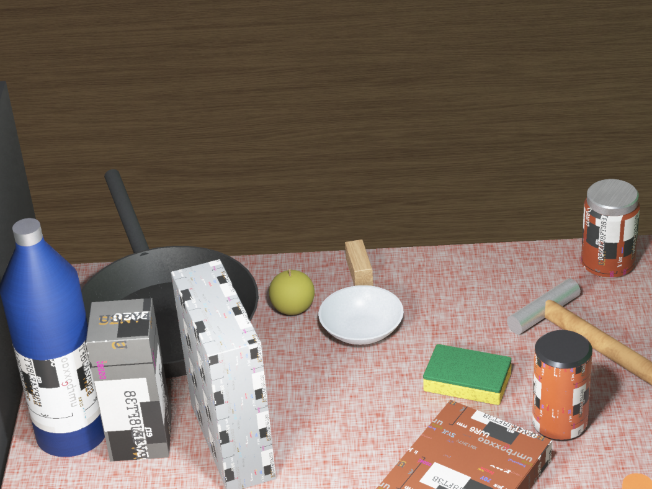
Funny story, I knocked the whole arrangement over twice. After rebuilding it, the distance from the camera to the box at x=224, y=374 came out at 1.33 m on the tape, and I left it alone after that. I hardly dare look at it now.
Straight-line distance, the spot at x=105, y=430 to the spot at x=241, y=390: 0.17 m.
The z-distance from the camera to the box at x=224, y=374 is 1.33 m.
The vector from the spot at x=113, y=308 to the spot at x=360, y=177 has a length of 1.55 m.
